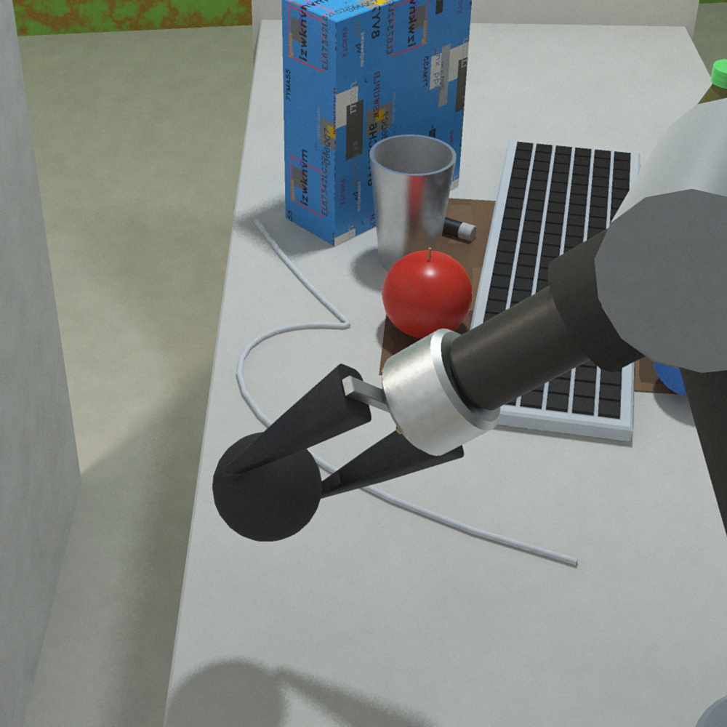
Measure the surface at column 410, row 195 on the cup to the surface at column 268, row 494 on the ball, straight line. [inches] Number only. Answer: 16.6
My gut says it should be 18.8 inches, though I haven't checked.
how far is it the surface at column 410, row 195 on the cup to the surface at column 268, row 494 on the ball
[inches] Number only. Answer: 16.6
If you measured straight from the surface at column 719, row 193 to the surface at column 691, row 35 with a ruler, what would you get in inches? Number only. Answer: 46.5
